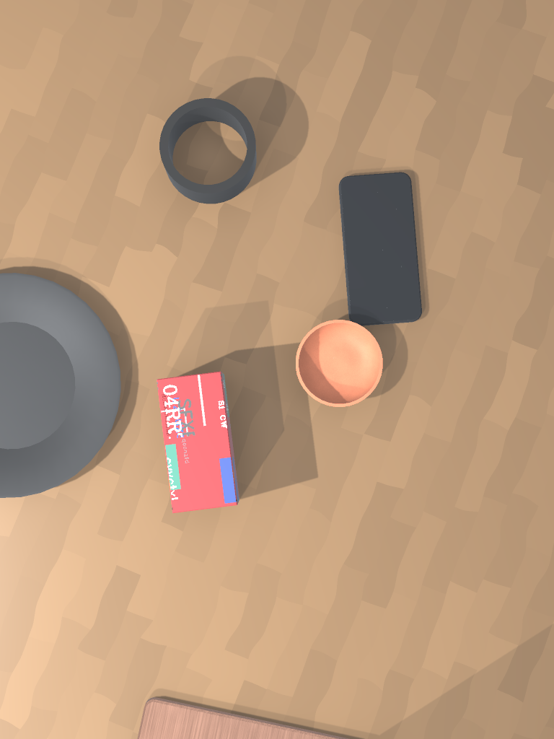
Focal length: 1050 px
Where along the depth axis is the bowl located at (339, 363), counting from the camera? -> around 1.04 m
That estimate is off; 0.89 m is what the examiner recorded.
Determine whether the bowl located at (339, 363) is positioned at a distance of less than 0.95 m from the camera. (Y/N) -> Y
